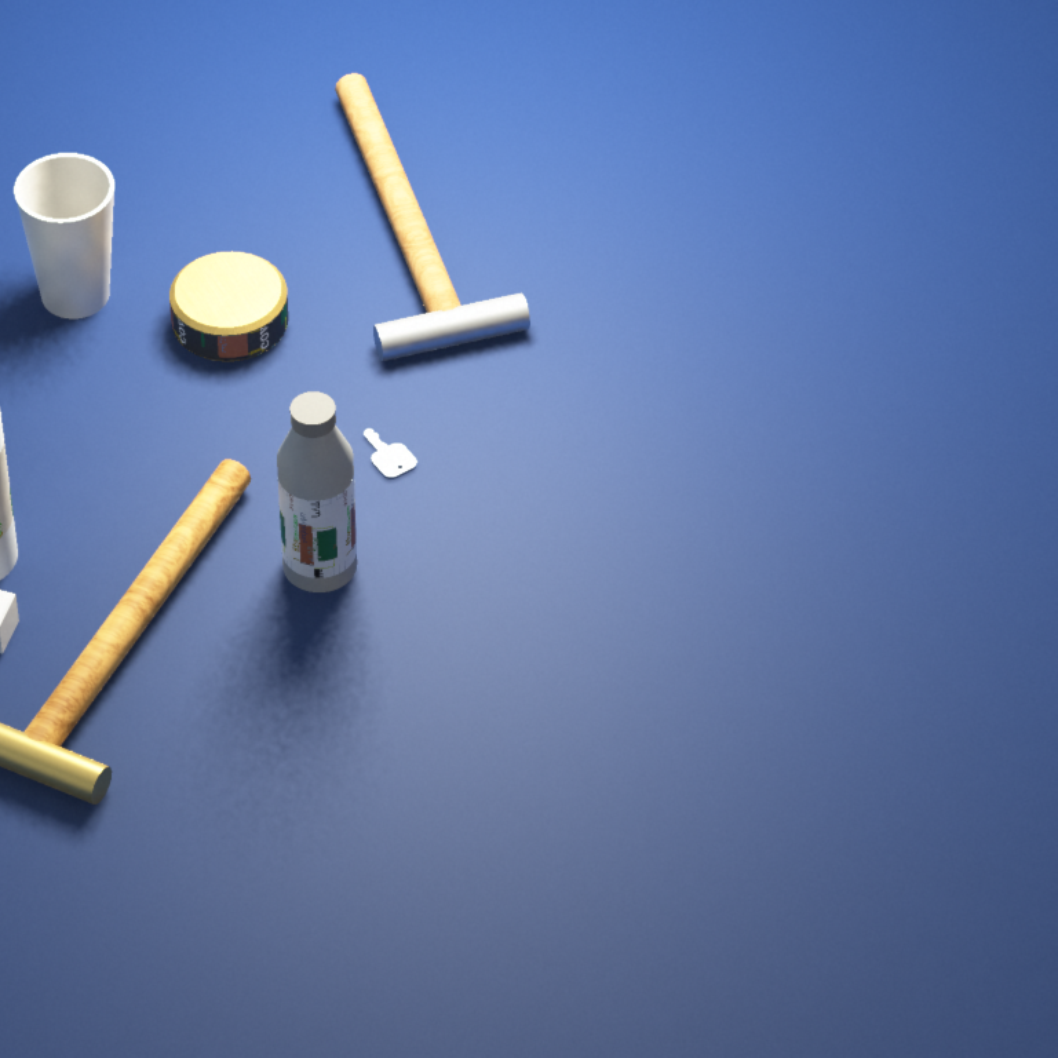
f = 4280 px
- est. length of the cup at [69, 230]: 0.12m.
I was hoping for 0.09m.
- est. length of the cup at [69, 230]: 0.12m.
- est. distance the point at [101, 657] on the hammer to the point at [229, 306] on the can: 0.33m.
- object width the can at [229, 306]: 0.08m.
